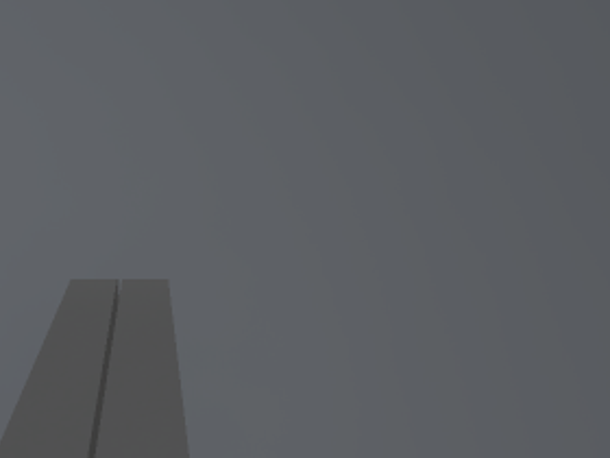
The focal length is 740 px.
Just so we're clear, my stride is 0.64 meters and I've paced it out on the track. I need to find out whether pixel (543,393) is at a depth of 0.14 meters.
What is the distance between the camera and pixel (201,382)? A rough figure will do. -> 0.13 meters from the camera.
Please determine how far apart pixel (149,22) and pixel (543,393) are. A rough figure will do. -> roughly 0.11 meters
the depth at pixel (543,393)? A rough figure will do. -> 0.17 meters, roughly.
